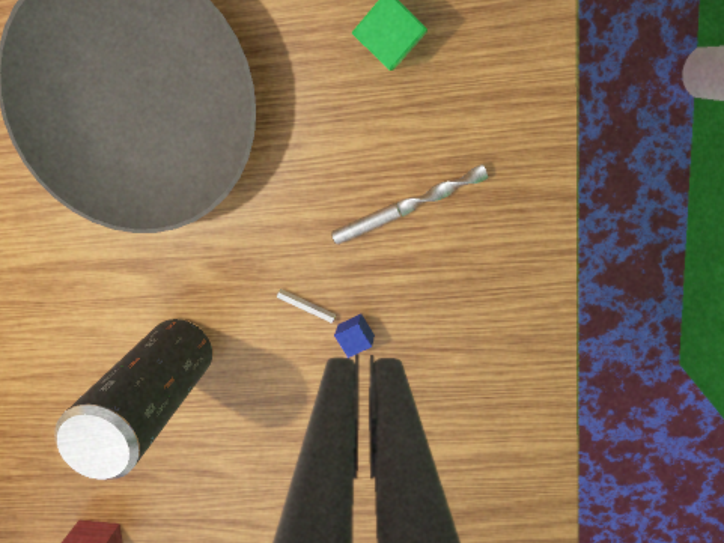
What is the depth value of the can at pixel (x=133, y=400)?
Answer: about 36.8 centimeters
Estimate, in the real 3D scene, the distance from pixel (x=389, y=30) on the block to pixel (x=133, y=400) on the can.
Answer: about 27.4 centimeters
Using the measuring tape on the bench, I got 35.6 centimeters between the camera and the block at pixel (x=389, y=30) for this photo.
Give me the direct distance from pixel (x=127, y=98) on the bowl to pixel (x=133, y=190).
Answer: about 6.4 centimeters
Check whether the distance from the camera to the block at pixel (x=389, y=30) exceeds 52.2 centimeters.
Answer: no
